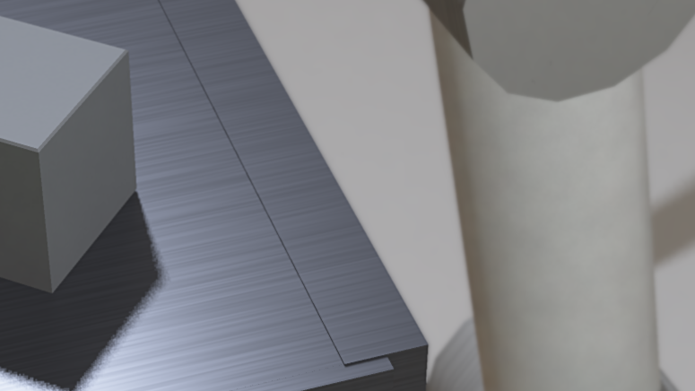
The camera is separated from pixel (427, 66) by 2386 mm.
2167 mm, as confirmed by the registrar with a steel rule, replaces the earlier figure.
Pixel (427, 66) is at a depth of 2167 mm.
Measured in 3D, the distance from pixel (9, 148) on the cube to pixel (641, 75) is 308 mm.
